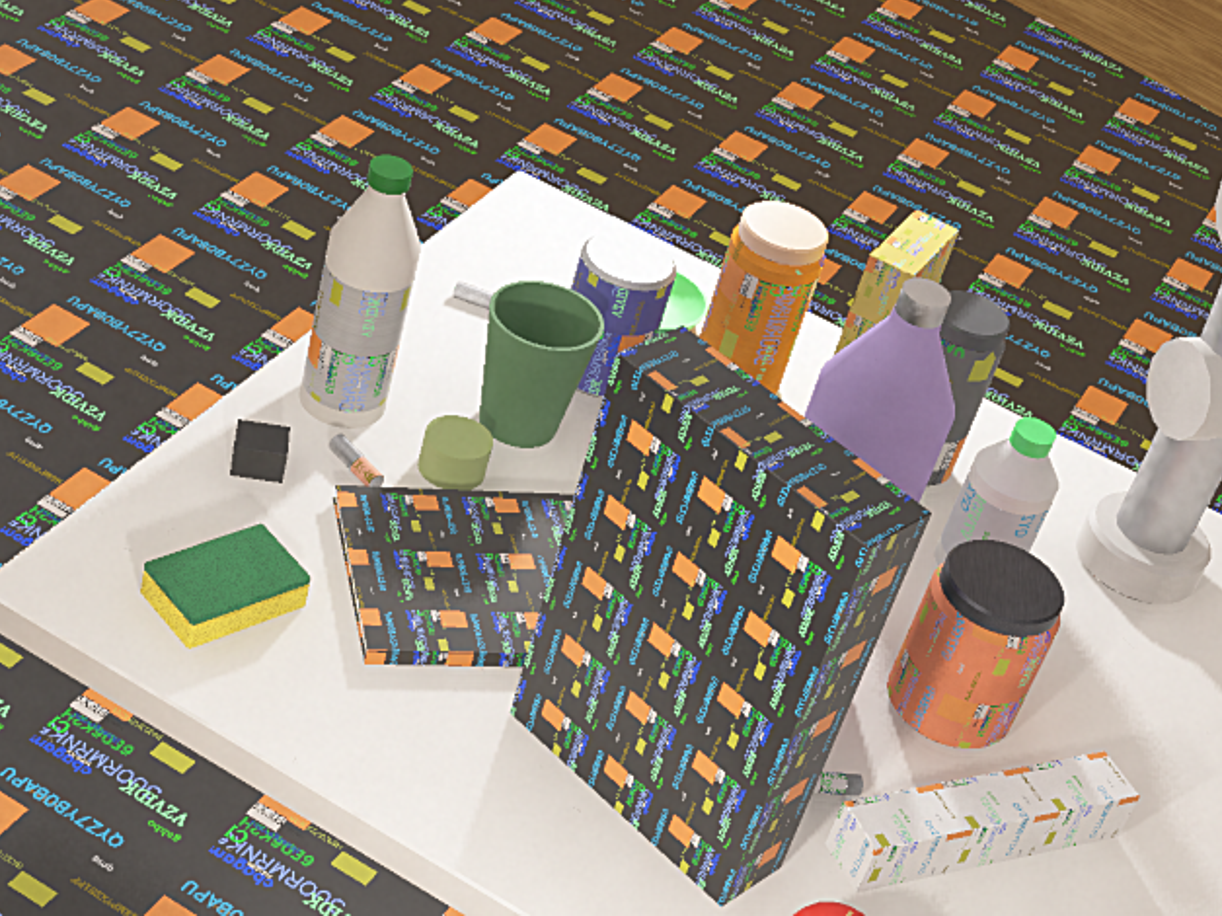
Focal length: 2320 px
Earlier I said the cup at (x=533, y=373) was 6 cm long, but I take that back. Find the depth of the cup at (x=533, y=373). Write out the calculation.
Physical size ≈ 12.2 cm
Endpoints: (491, 435), (561, 285)
Apparent size = √((561 − 491)² + (435 − 285)²) = 166 px
Depth = focal length × physical size ÷ apparent size = 2320 × 12.2 ÷ 166 = 170.5 cm
